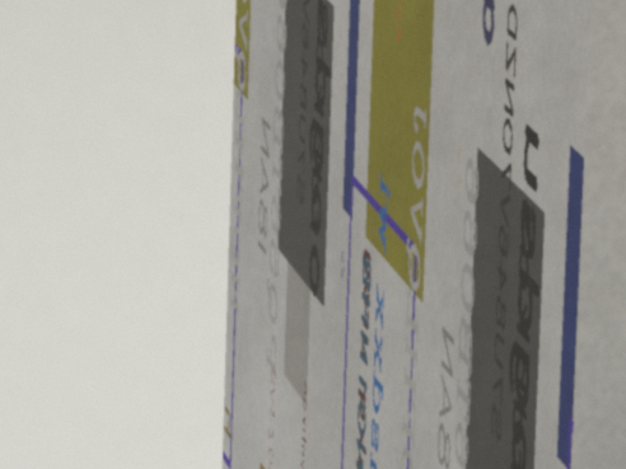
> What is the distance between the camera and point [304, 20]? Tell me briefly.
Approximately 59 cm.
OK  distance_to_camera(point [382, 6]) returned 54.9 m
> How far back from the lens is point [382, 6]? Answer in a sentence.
That 54.9 m doesn't fit this picture. I'd estimate 54.9 cm.
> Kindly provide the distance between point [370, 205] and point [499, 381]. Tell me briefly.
Close to 6.1 cm.
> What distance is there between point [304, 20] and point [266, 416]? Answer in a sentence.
It's about 4.9 cm.
